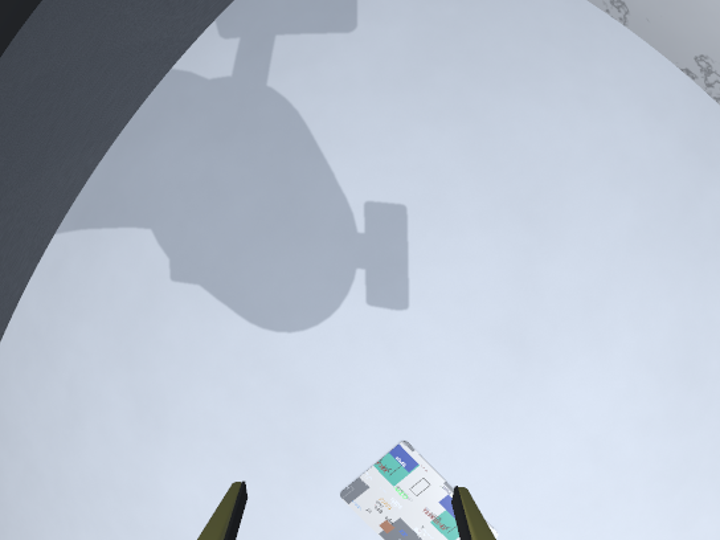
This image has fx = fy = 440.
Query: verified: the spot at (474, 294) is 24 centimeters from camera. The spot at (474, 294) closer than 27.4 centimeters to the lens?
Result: Yes
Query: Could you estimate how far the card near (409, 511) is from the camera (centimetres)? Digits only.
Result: 23.1
